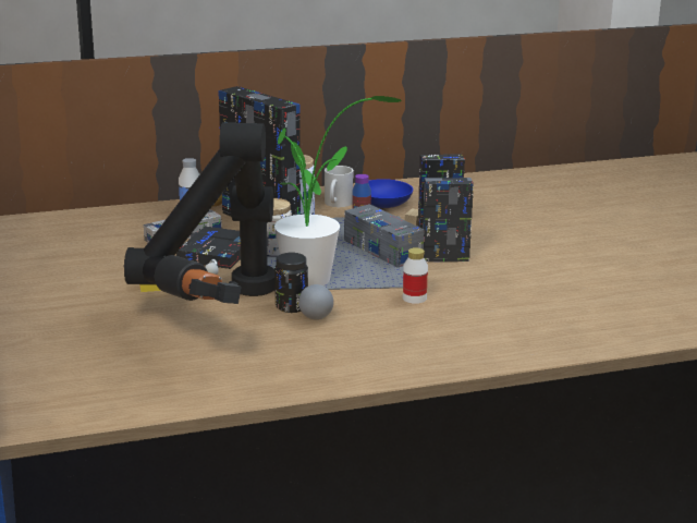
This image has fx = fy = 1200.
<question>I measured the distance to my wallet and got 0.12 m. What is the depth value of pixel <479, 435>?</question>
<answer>Approximately 3.07 m.</answer>
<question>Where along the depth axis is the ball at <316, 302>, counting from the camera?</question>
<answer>Approximately 2.23 m.</answer>
